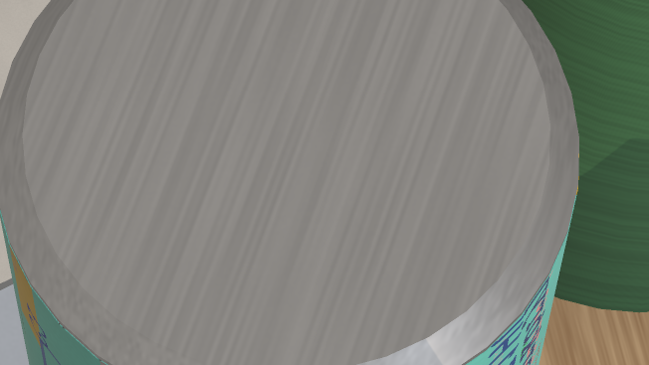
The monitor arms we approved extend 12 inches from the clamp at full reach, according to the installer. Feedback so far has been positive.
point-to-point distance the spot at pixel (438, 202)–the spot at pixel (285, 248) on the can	0.8 inches.
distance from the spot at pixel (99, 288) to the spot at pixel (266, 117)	1.2 inches.
